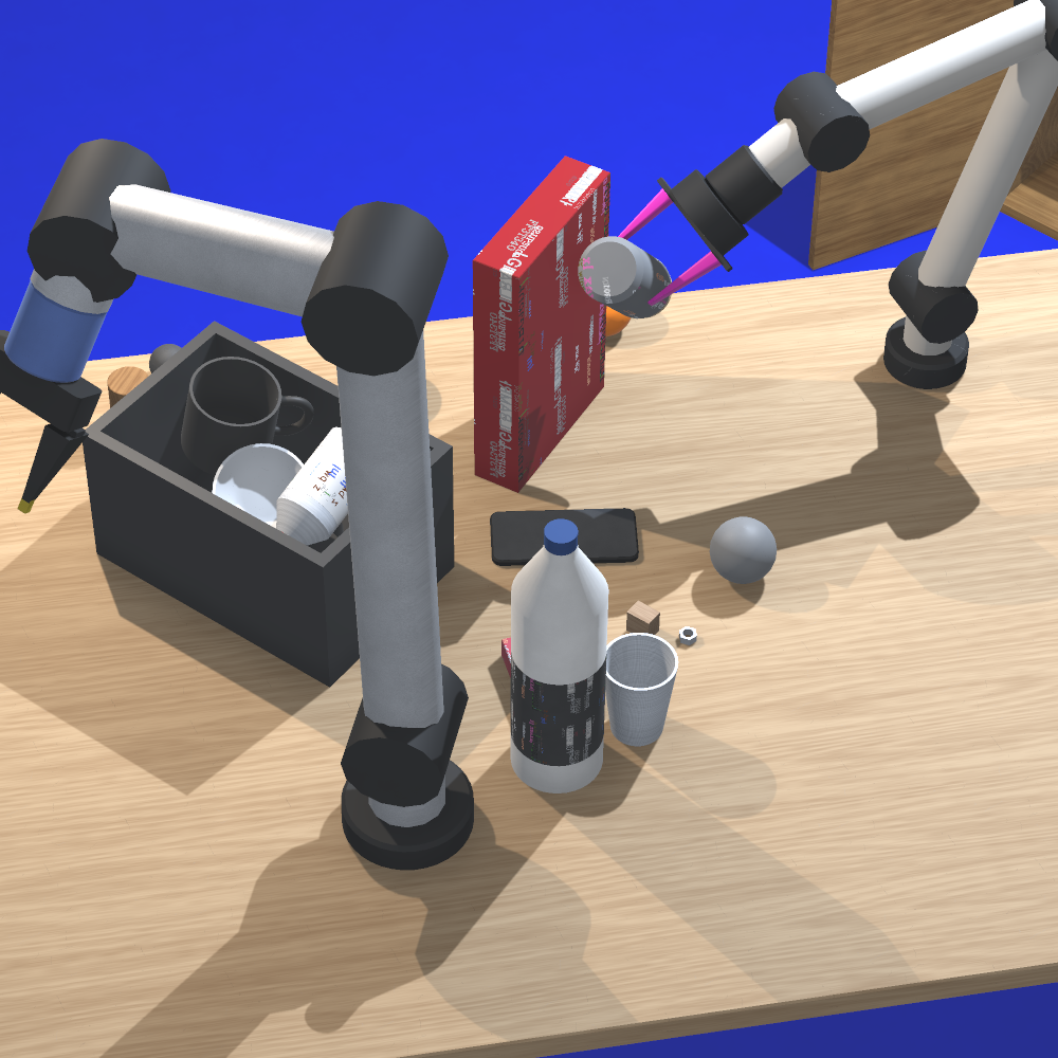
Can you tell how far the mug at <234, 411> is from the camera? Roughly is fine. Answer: 11 ft
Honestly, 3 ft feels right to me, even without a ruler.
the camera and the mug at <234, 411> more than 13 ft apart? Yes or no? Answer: no
